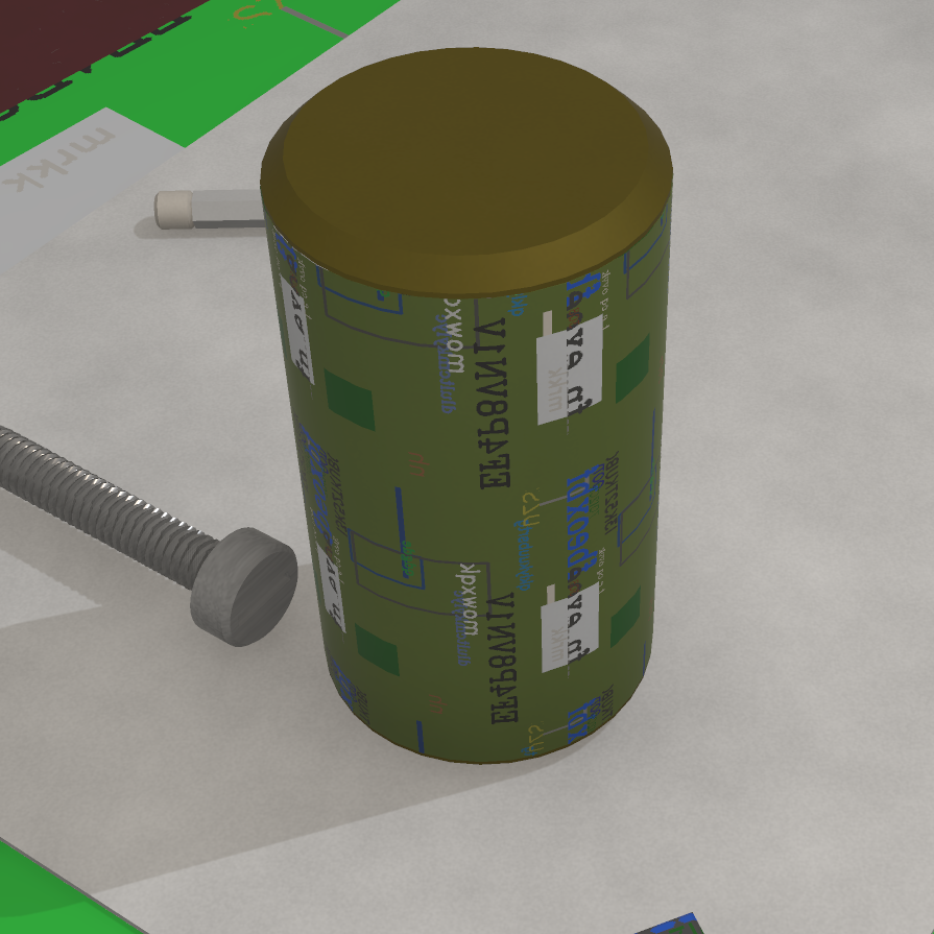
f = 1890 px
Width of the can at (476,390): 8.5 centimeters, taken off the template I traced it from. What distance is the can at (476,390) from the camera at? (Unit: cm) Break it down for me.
Physical span = 8.5 cm (given)
Endpoints: (294, 430), (663, 379)
Span in the image = √((663 - 294)² + (430 - 379)²) = 373 px
Depth = focal length · physical span / span in the image = 1890 · 8.5 / 373 = 43.1 cm
